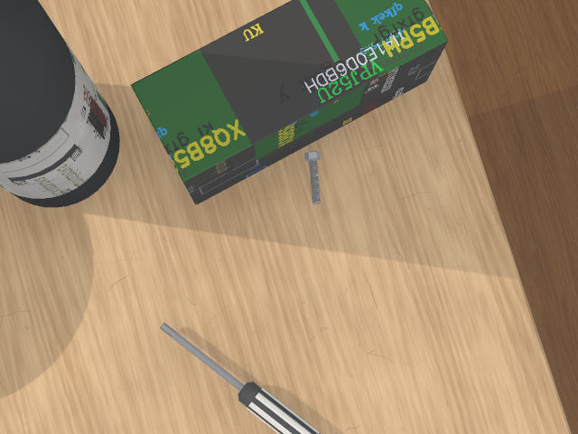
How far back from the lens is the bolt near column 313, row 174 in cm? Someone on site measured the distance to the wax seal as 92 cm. About 69.1 cm.
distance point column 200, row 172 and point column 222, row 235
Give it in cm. approx 9.7 cm
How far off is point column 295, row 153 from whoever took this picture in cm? 70 cm from the camera.
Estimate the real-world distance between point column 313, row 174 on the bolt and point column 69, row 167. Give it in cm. My estimate is 16.8 cm.
